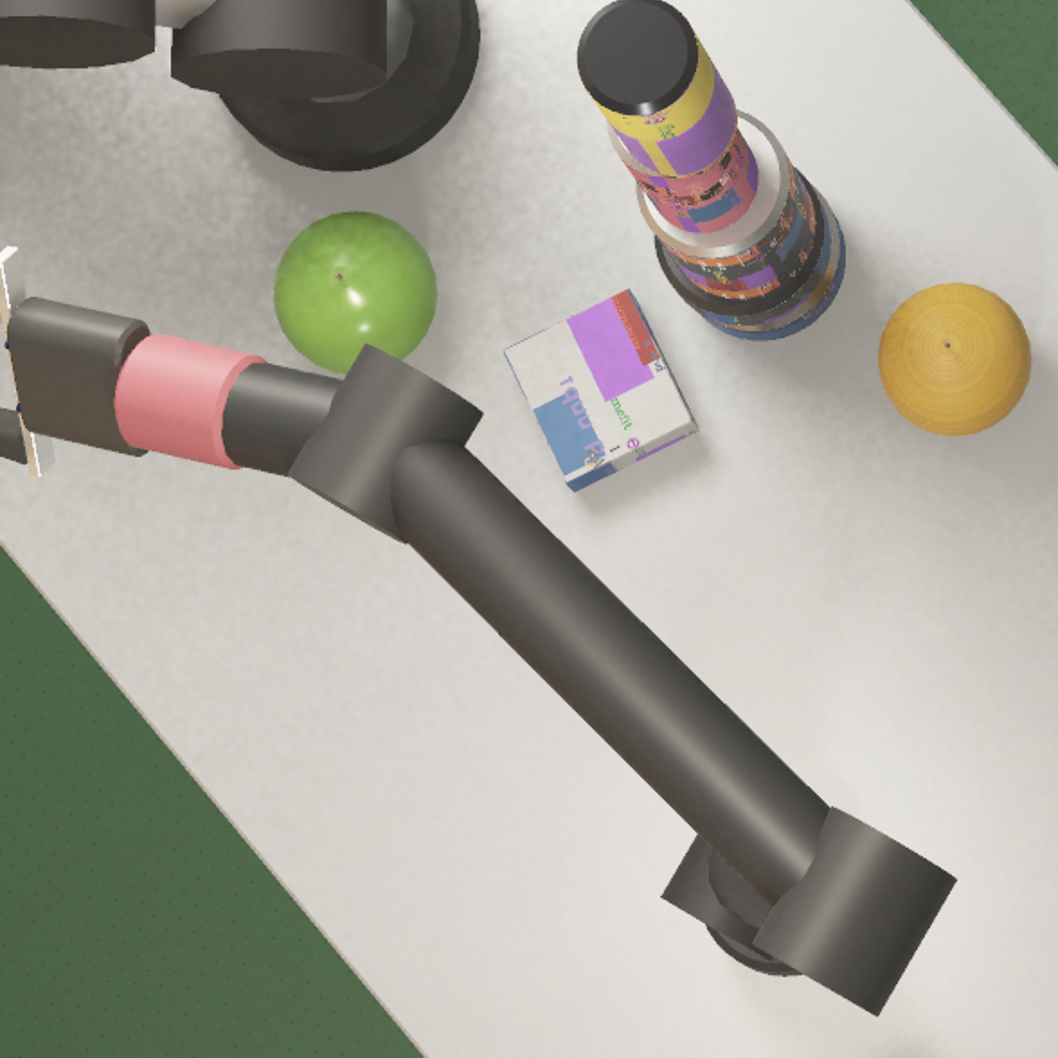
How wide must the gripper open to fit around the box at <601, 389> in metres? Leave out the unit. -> 0.07
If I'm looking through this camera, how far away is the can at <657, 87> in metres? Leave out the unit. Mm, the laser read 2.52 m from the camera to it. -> 2.52
